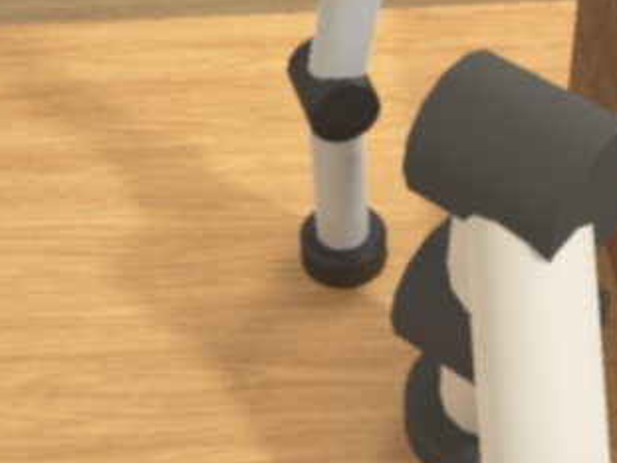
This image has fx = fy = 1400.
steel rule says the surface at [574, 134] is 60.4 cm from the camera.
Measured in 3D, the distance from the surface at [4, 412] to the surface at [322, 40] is 28.6 cm.
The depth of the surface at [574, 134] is 60.4 cm.
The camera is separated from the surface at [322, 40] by 73.5 cm.
